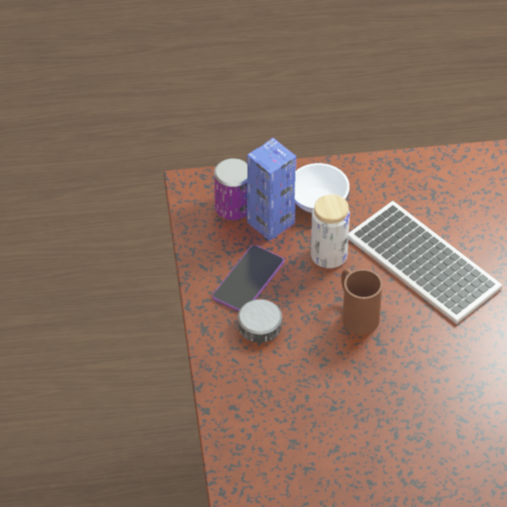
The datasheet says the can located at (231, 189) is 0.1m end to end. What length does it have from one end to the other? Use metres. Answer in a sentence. Along its longest axis, the can located at (231, 189) measures 0.1m.
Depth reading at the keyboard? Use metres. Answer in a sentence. In camera coordinates, the keyboard has a depth of 3.5m.
